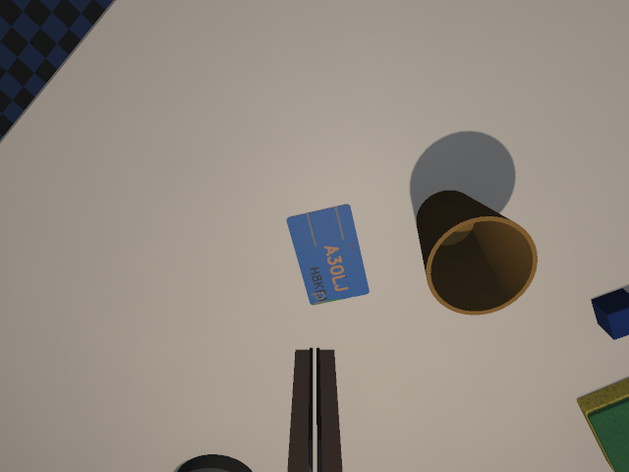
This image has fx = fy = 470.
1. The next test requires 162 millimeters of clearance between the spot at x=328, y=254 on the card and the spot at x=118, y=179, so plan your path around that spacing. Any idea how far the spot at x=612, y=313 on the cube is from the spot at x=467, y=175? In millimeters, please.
170 millimeters
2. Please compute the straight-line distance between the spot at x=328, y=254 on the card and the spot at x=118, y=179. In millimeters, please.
181 millimeters
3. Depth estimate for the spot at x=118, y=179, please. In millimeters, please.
373 millimeters
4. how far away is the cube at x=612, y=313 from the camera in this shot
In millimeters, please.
387 millimeters
